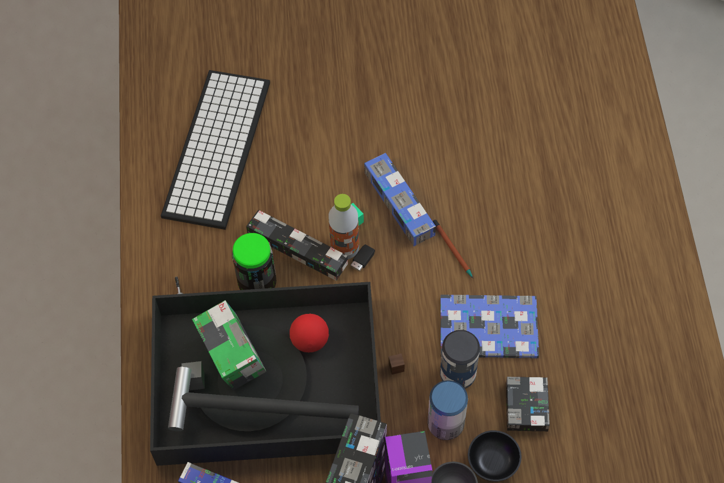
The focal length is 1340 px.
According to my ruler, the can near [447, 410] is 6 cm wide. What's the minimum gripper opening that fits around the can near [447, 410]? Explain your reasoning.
Actual size ≈ 6.0 cm, as given
Answer: 6.0 cm
